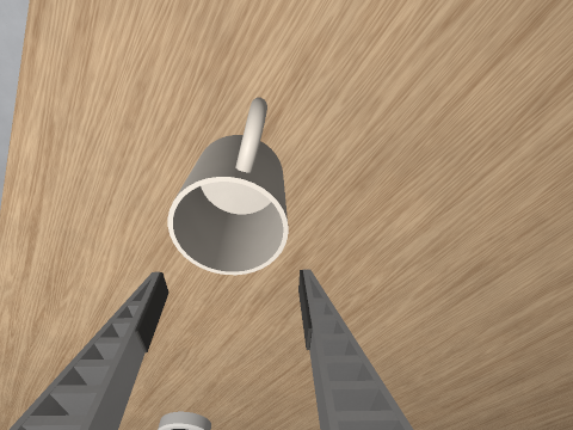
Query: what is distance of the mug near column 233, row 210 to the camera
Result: 246 mm
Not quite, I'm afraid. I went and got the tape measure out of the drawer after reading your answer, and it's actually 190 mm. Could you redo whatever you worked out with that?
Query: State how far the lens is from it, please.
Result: 190 mm
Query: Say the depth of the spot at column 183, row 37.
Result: 137 mm
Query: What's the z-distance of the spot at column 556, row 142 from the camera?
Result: 180 mm
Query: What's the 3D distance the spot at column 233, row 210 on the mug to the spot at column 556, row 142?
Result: 203 mm
